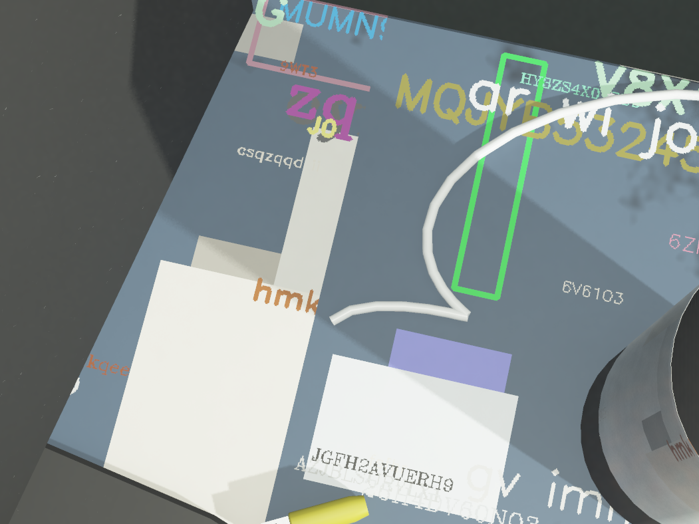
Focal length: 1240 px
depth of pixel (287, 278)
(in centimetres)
54.3
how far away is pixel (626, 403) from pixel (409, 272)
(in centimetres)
13.5
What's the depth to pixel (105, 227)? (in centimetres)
40.9
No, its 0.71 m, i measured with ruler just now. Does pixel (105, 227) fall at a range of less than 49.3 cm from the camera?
No
